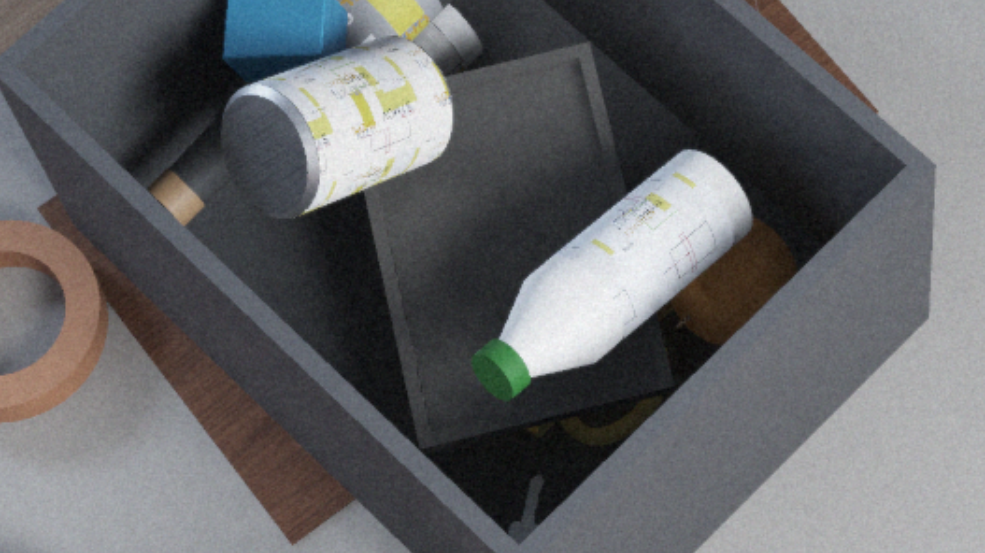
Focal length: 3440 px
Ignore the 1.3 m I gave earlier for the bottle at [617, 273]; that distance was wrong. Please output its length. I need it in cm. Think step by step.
Distance from the camera ≈ 179.9 cm
Edge pixels: (482, 384), (733, 177)
Size in the image = sqrt((733 - 482)^2 + (384 - 177)^2) = 325 px
Physical size = distance from the camera * size in the image / focal length = 179.9 * 325 / 3440 = 17.0 cm
